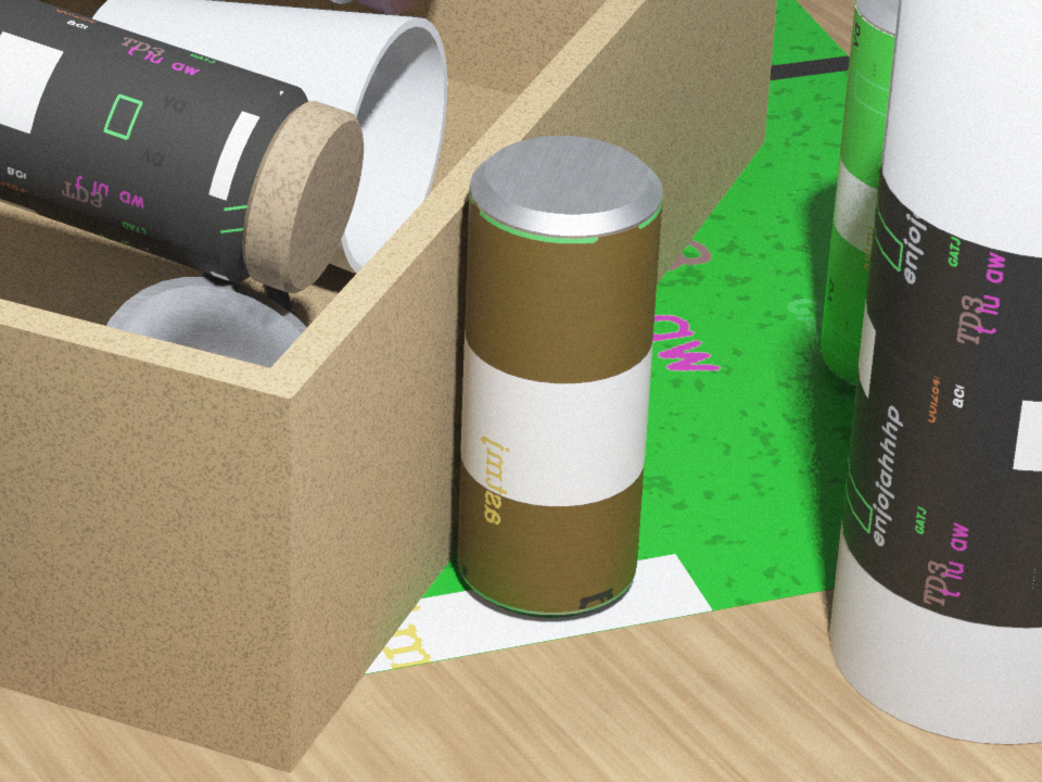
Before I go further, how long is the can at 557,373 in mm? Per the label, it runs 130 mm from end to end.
130
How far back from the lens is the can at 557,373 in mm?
834
